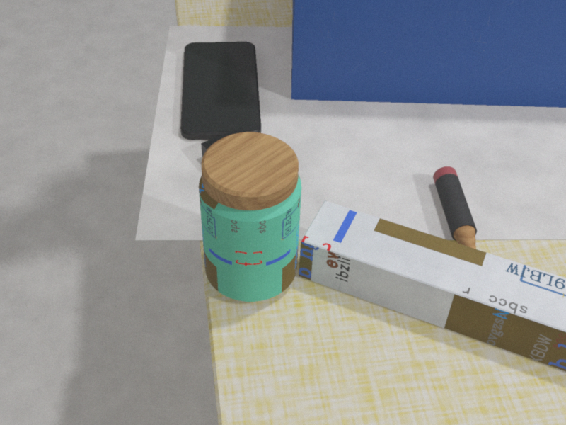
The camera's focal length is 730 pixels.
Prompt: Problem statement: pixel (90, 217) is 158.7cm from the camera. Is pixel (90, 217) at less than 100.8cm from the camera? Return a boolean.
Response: False

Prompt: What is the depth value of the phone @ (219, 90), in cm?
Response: 74.2cm.

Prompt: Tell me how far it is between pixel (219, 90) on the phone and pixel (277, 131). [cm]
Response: 8cm.

